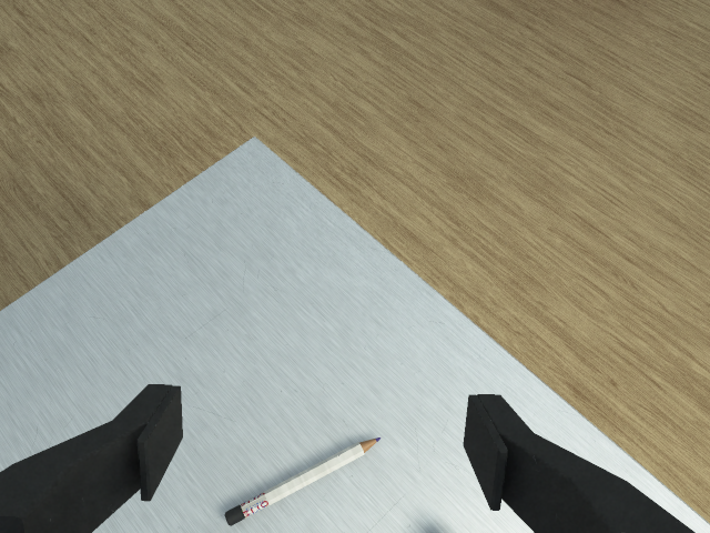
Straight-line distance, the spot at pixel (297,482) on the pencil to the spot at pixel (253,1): 2062 mm.
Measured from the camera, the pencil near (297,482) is 307 mm away.
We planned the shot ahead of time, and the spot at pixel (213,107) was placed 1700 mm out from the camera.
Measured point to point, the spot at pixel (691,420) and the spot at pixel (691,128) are 1033 mm apart.
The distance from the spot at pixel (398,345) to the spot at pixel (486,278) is 1133 mm.
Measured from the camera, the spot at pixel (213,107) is 1700 mm away.
